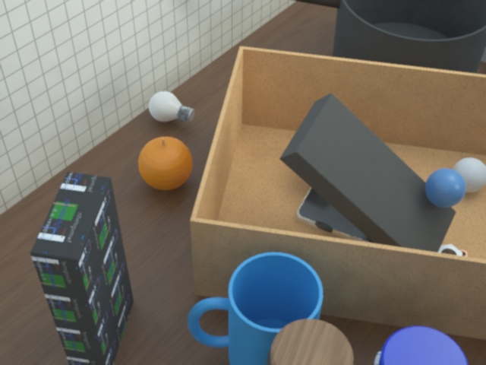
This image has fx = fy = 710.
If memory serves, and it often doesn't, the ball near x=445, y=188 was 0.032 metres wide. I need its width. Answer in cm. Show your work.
Distance from the camera ~ 70.9 cm
Edge pixels: (425, 187), (465, 187)
Span in pixels = 465 - 425 = 40 px
True span = distance from the camera * span in pixels / focal length = 70.9 * 40 / 710 = 4.0 cm
